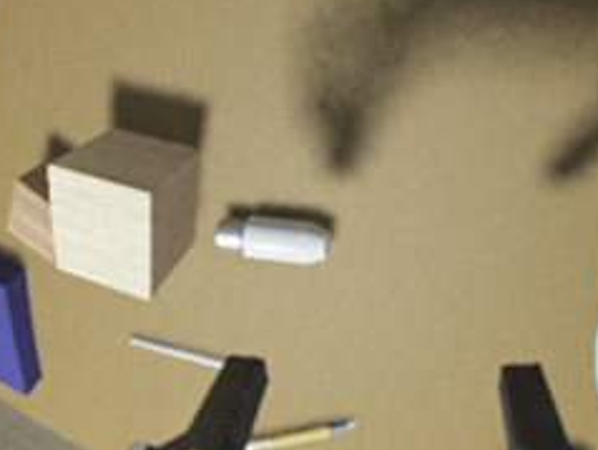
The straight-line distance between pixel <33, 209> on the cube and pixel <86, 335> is 102 millimetres.
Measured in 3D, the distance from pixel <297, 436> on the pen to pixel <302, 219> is 132 millimetres.
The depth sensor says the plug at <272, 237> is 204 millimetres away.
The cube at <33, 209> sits 211 millimetres from the camera.
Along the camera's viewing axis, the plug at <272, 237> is 204 millimetres out.
